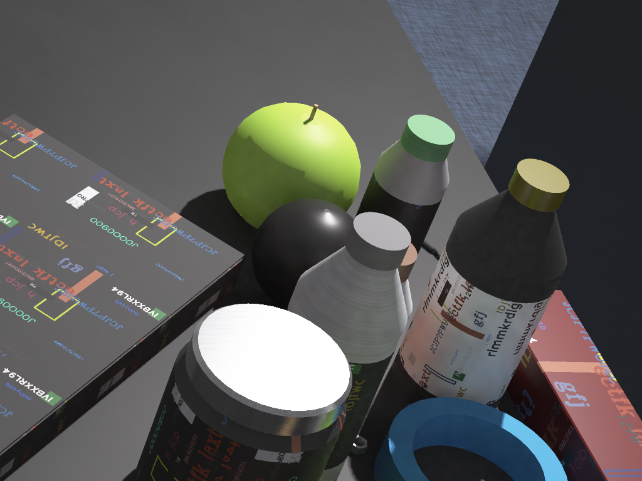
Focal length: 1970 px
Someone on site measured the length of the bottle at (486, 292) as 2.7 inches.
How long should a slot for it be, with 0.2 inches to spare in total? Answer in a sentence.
That would be 2.9 inches.

